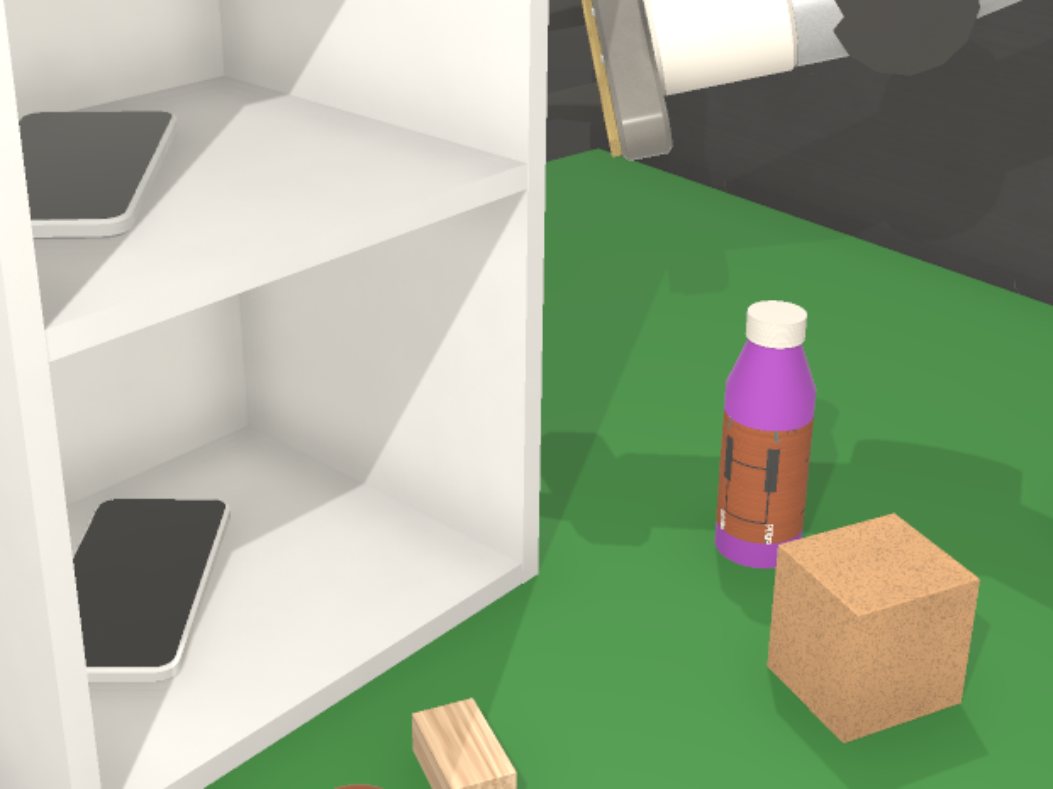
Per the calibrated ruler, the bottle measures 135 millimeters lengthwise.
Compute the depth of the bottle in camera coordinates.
710 millimeters.
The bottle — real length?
135 millimeters.
